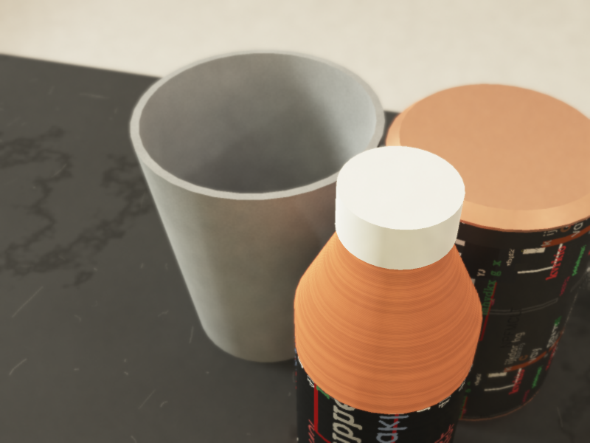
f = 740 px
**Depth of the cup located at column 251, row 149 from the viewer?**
roughly 31.8cm

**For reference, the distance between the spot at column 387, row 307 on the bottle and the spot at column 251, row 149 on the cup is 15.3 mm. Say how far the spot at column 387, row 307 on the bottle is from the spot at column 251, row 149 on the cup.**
It looks closer to 15.3cm, so I'd double-check that 15.3 mm.

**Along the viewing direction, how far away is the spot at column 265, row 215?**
roughly 23.7cm

